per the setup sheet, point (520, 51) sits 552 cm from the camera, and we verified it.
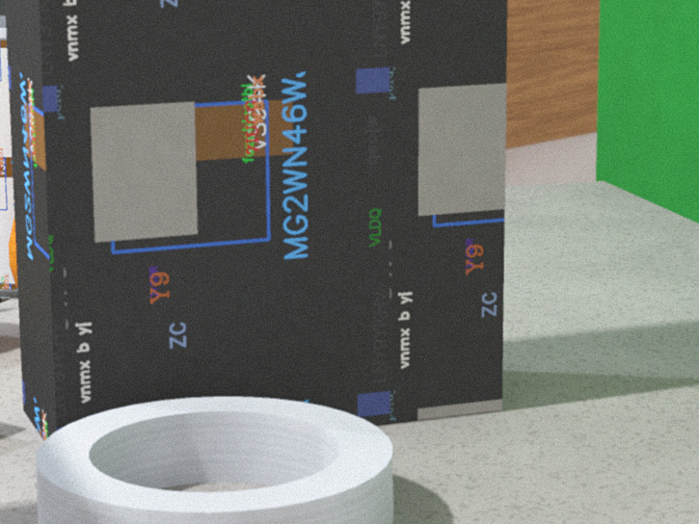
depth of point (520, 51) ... 552 cm
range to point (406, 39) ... 64 cm
